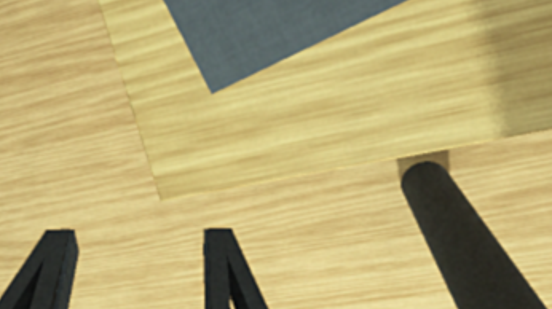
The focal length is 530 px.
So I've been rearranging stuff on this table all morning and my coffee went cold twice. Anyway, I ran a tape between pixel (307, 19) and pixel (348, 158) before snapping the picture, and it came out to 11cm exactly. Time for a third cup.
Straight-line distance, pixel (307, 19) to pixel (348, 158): 11cm.
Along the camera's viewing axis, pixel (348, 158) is 42.3cm out.
